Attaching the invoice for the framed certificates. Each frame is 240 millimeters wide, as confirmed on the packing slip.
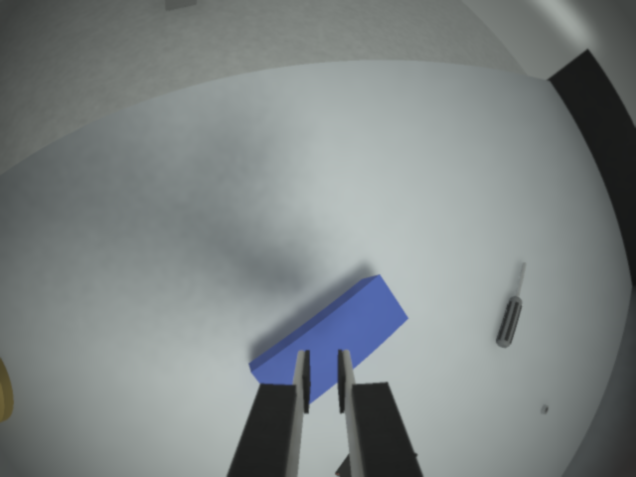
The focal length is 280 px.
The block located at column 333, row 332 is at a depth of 207 millimeters.
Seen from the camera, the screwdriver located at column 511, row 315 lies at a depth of 296 millimeters.
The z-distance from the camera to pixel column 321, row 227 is 265 millimeters.
